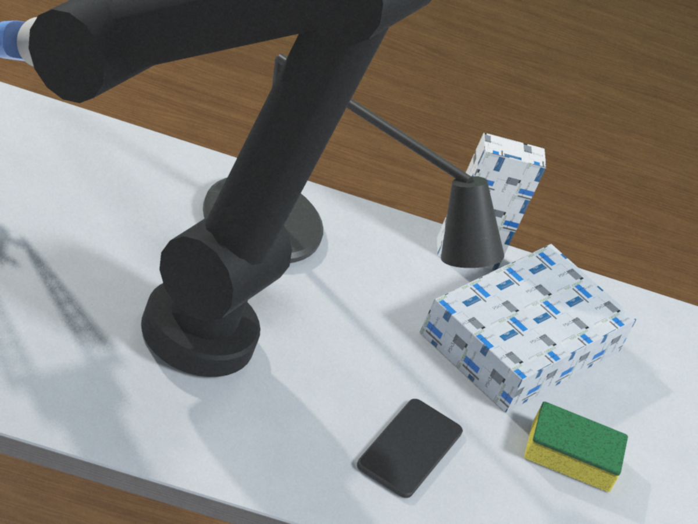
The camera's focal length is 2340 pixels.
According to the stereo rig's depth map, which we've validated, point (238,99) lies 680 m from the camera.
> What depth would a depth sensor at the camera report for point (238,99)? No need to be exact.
That 680 m doesn't fit this picture. I'd estimate 4.4 m.
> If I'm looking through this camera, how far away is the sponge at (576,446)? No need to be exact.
2.7 m
